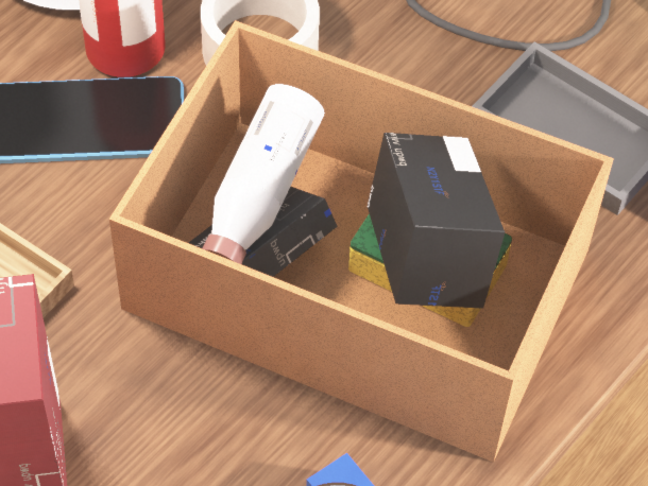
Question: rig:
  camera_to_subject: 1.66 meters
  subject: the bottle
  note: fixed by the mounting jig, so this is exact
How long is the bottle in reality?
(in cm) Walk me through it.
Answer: Distance ≈ 166.0 cm, as given
Opposite edges: (222, 256), (300, 90)
Span in pixels = √((300 - 222)² + (256 - 90)²) = 183 px
Focal length ≈ 1750 px
Physical span = distance × span in pixels / focal length = 166.0 × 183 / 1750 = 17.4 cm
